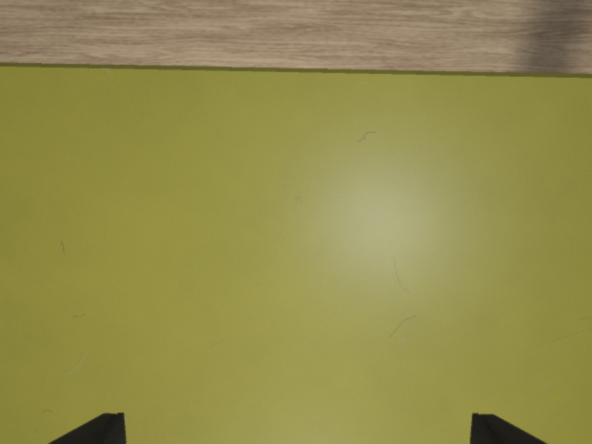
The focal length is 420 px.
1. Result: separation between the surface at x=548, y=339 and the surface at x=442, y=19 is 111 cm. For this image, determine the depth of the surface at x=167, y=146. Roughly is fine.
24 cm
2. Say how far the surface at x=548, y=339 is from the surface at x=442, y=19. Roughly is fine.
111 cm
